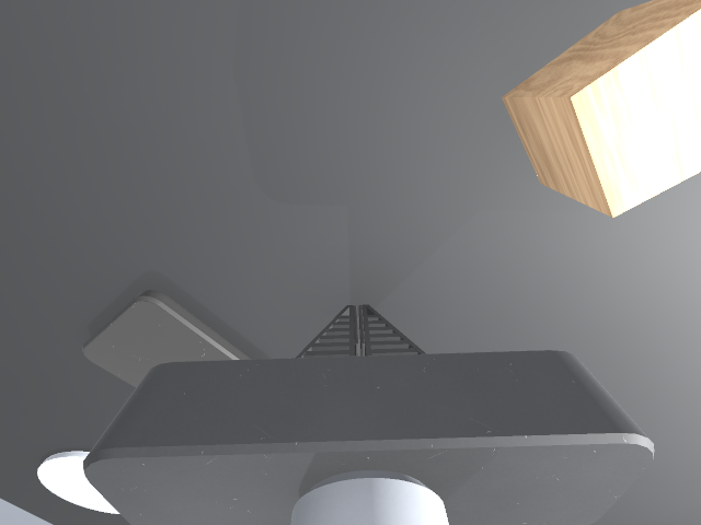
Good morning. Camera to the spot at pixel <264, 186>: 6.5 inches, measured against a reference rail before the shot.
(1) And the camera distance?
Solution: 6.5 inches
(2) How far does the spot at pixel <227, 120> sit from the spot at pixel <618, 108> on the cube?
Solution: approximately 6.4 inches
